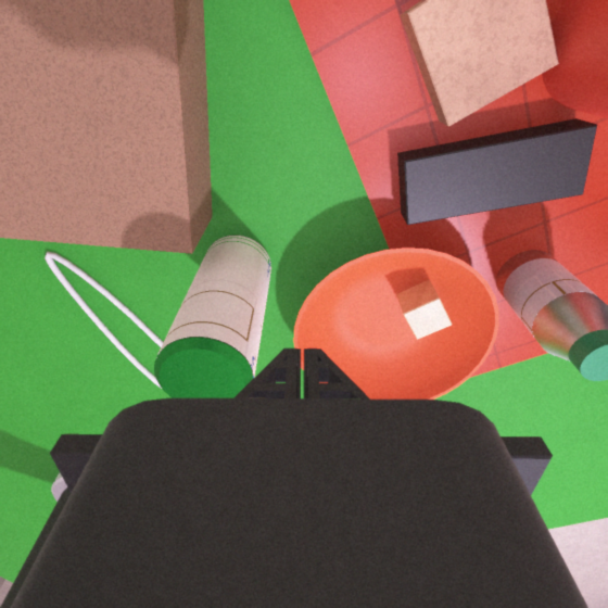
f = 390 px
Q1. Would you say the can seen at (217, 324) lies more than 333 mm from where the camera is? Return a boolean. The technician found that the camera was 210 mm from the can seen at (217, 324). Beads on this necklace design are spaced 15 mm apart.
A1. False

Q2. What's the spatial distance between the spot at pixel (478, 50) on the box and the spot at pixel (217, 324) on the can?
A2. I get 210 mm.

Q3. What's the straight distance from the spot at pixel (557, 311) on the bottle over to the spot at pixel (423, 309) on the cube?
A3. I get 86 mm.

